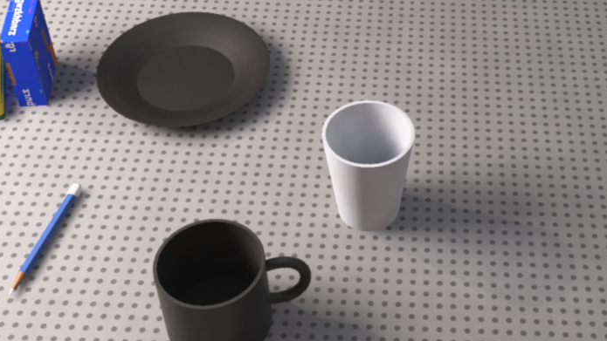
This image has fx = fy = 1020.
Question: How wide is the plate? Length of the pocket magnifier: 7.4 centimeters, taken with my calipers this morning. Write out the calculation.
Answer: Depth: about 109.2 cm
Opposite edges: (96, 76), (269, 62)
Span in pixels = sqrt((269 - 96)^2 + (76 - 62)^2) = 174 px
Physical span = depth * span in pixels / focal length = 109.2 * 174 / 1020 = 18.6 cm
